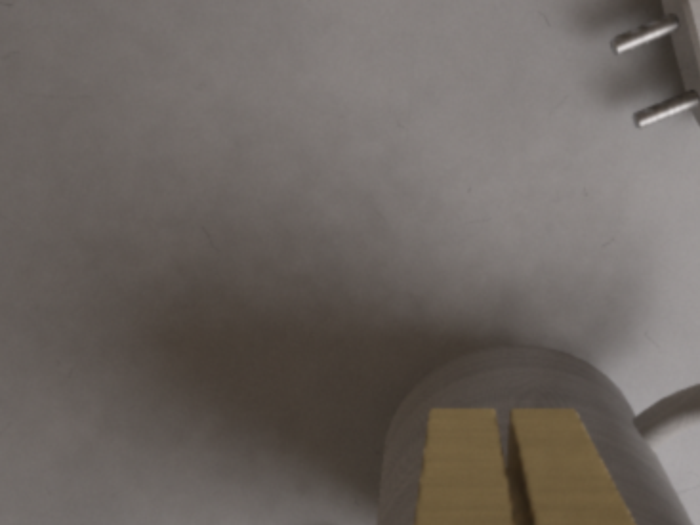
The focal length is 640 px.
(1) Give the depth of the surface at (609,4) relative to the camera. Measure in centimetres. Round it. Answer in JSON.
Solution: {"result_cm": 15}
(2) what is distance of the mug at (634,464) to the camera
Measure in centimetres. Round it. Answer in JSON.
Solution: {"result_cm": 14}
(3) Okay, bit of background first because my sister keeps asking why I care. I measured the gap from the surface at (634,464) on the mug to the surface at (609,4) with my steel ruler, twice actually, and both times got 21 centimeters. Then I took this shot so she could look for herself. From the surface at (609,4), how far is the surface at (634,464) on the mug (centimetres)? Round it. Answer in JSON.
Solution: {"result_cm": 21}
